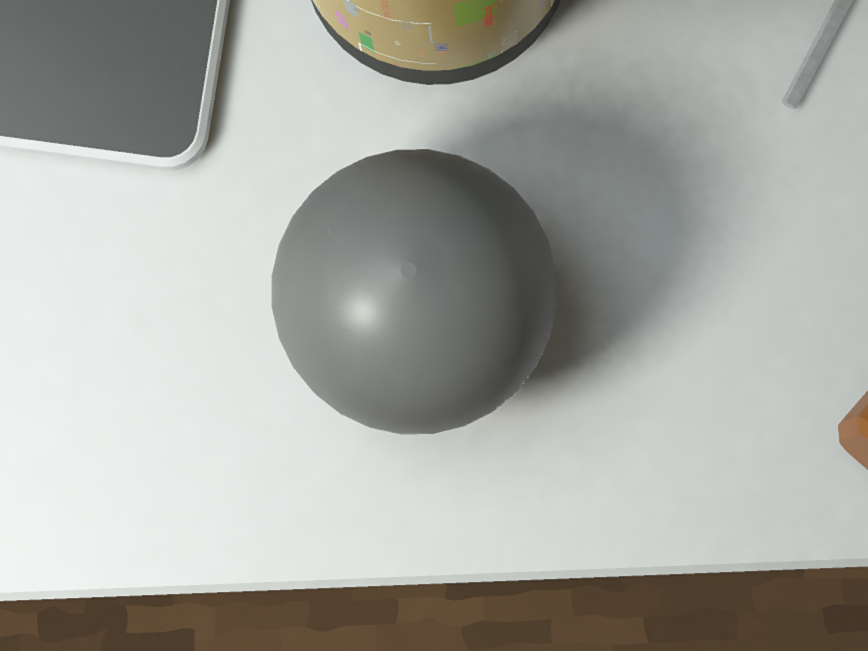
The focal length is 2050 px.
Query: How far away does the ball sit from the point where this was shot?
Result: 445 millimetres.
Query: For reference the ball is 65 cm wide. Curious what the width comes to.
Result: 65 cm can't be right. It looks like about 65 millimetres.
